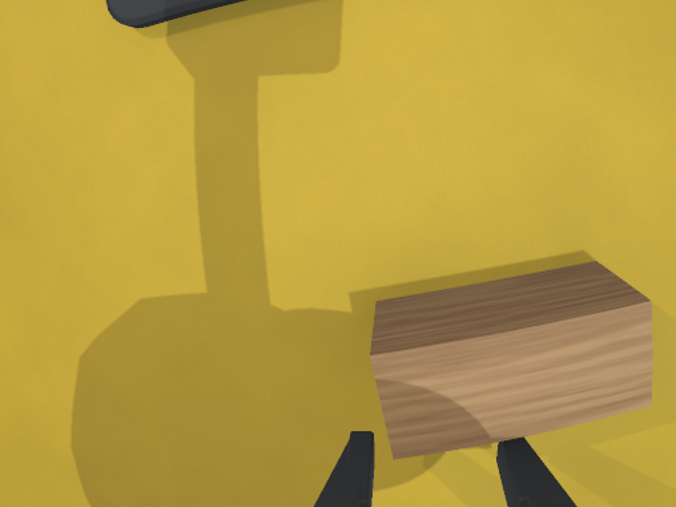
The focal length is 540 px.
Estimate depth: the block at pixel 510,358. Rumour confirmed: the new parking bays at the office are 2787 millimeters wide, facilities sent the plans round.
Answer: Around 119 millimeters.
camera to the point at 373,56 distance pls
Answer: Around 143 millimeters.
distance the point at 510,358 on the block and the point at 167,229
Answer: Around 108 millimeters.
